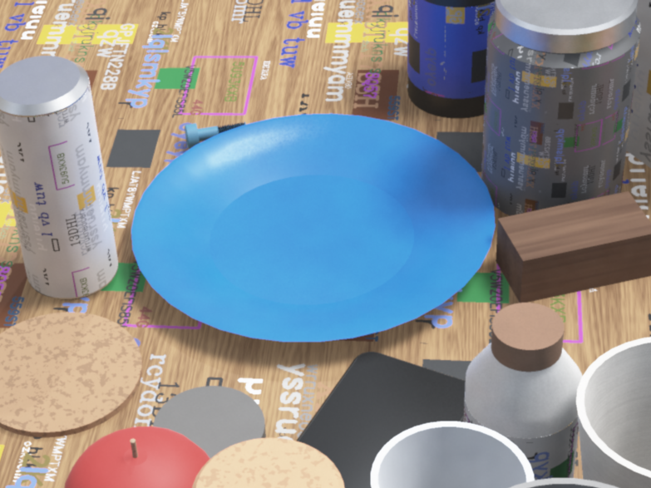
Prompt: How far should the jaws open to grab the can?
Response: My estimate is 52 mm.

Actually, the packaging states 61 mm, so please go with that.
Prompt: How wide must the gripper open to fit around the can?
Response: 61 mm, going by the figure you gave.

